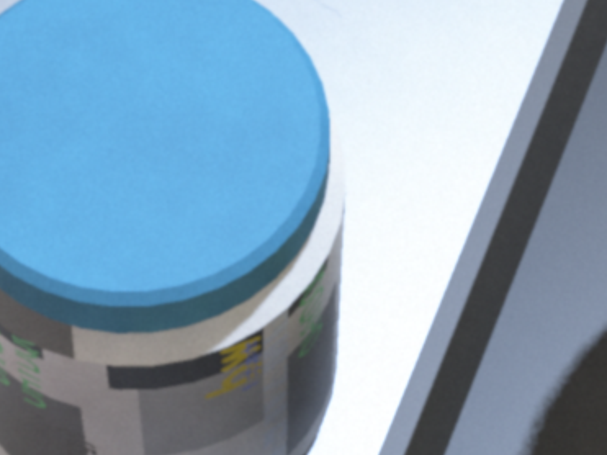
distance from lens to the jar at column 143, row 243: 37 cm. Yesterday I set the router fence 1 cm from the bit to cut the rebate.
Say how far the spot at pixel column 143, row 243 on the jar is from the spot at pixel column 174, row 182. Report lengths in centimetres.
I get 1 cm.

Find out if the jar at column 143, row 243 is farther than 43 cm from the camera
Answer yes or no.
no

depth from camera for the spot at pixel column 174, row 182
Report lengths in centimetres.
The camera is 37 cm from the spot at pixel column 174, row 182.

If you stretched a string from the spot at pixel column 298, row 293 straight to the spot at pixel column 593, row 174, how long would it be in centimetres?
Straight line: 10 cm.

